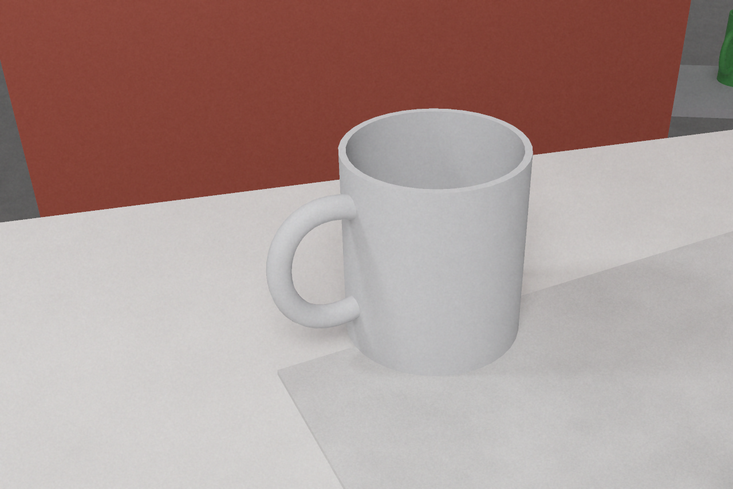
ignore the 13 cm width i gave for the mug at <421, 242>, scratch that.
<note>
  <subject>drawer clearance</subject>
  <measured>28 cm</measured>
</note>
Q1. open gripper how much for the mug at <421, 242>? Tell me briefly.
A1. Width-wise, the mug at <421, 242> comes in at 10 cm.

